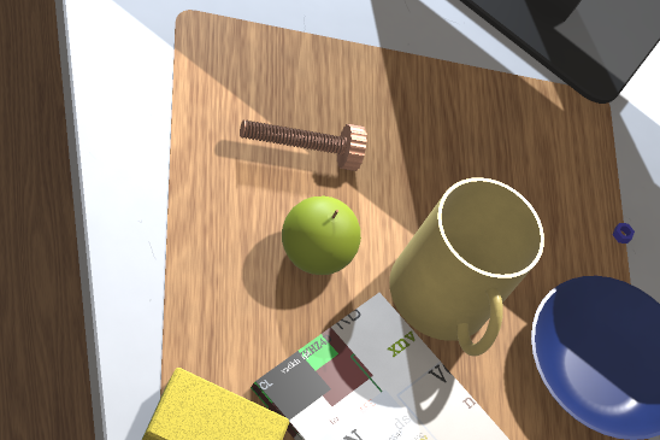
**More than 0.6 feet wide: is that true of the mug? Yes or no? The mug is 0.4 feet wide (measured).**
no

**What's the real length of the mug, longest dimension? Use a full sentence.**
Along its longest axis, the mug measures 0.6 feet.

